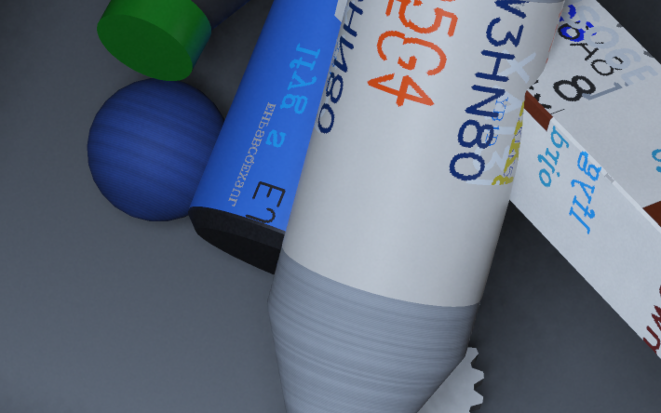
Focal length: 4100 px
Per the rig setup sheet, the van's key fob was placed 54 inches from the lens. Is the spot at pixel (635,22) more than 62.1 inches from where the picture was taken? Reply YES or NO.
NO.
